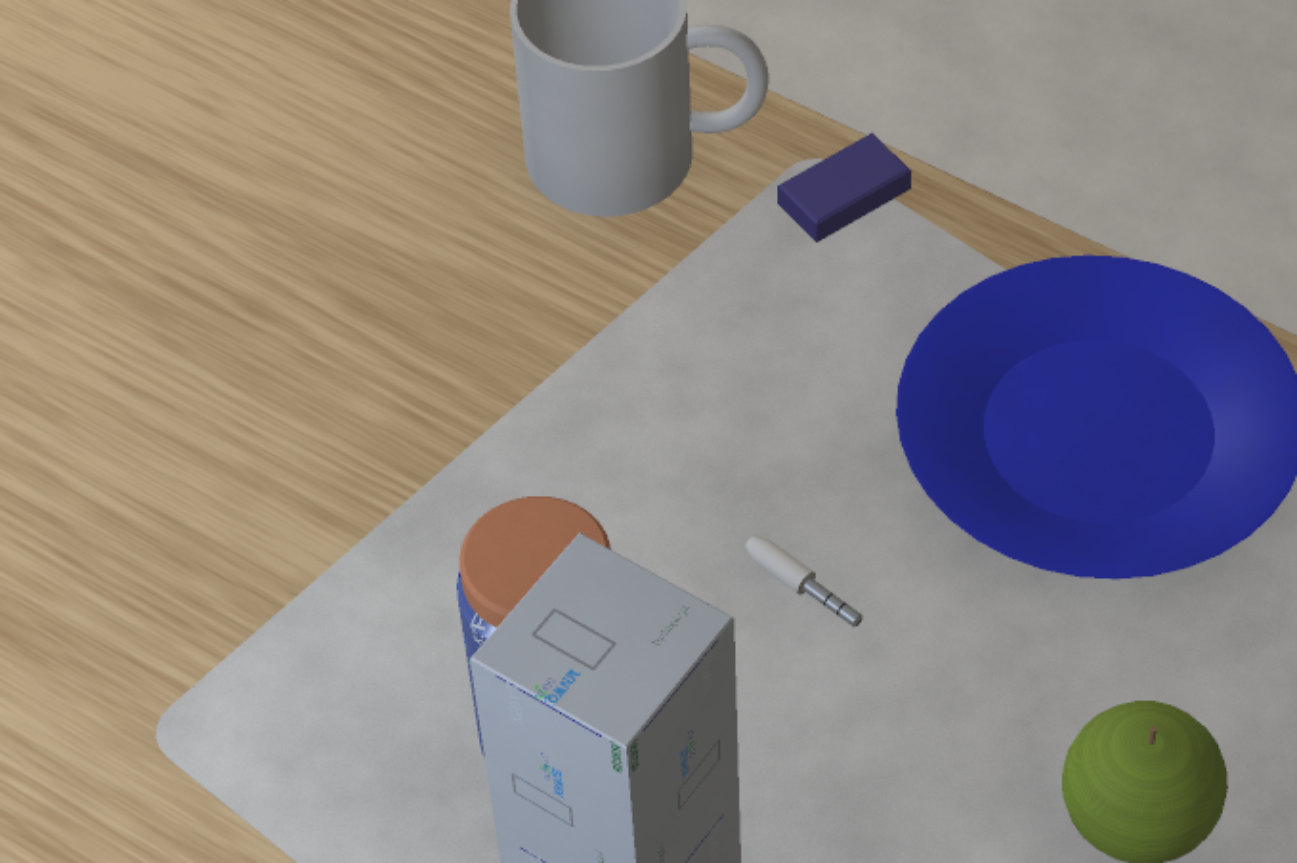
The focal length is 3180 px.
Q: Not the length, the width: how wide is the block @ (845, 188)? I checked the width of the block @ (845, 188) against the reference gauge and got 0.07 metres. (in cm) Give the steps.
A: True size ~ 7.0 cm (as stated)
So the width is 7.0 cm.
